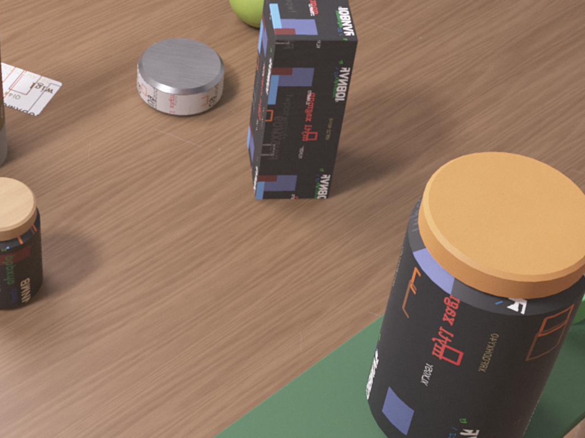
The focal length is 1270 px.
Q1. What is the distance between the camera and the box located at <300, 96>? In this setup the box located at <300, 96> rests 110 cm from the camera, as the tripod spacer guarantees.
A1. 110 cm

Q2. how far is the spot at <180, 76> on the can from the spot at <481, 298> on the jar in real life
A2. 74.8 cm

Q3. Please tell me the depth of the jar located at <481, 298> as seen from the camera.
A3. 54 cm

